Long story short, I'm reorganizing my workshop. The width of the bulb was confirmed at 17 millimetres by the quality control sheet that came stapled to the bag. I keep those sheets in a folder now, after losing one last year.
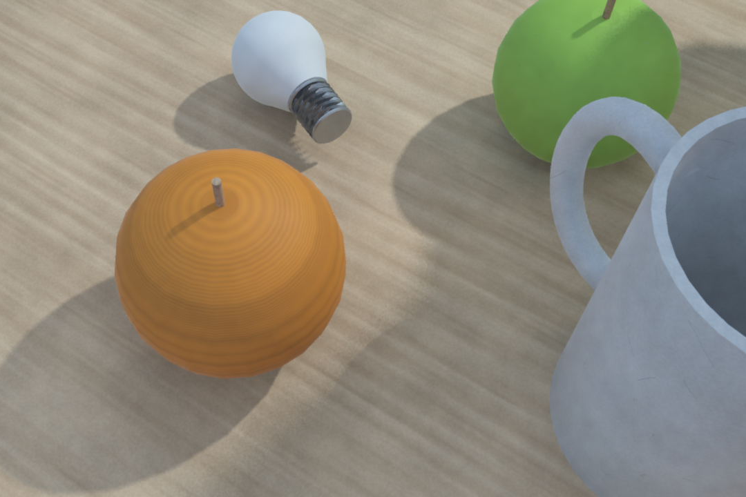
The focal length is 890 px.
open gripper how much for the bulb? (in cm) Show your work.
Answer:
Actual size = 1.7 cm (as stated)
Answer: 1.7 cm
